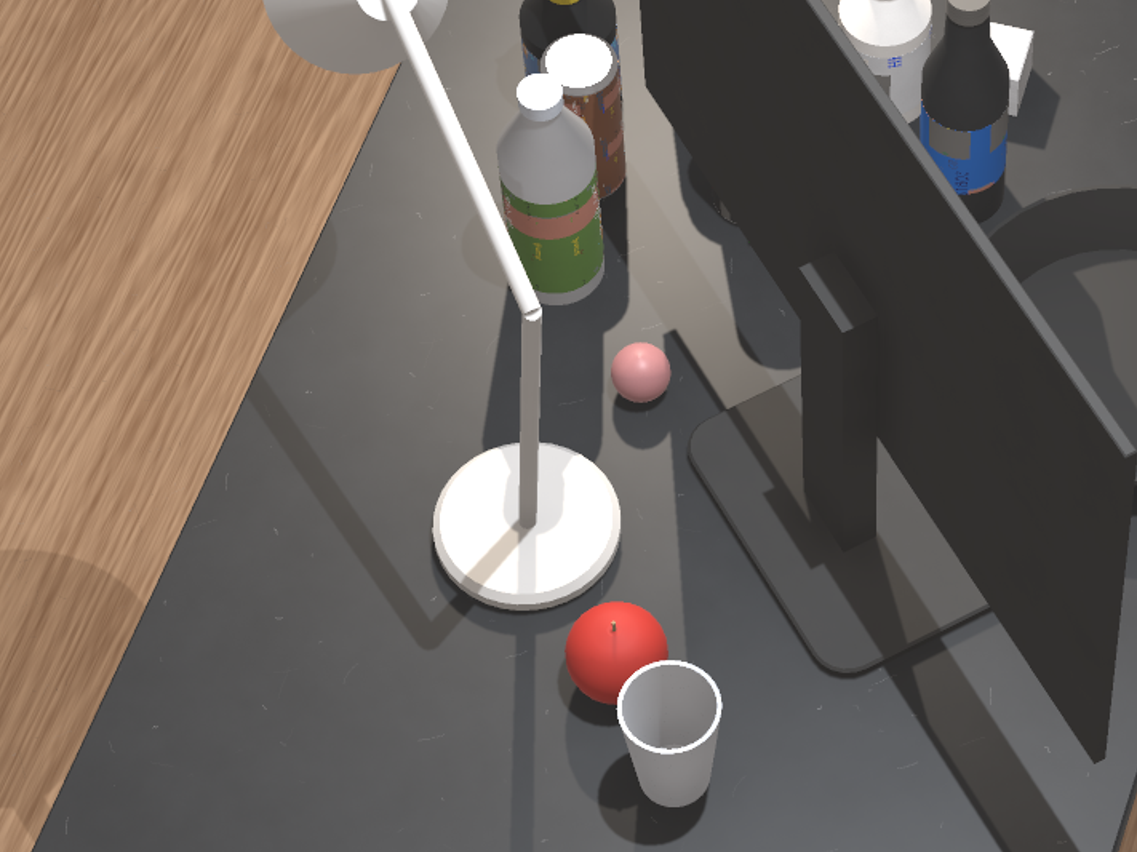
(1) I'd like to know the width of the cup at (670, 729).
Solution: Around 0.06 metres
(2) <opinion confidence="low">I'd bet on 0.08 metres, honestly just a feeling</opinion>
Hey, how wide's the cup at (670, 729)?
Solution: Around 0.06 metres
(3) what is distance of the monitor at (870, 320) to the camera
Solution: Around 2.61 metres
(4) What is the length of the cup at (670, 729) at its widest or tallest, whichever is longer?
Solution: Around 0.1 metres
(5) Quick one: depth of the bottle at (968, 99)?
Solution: Around 2.87 metres
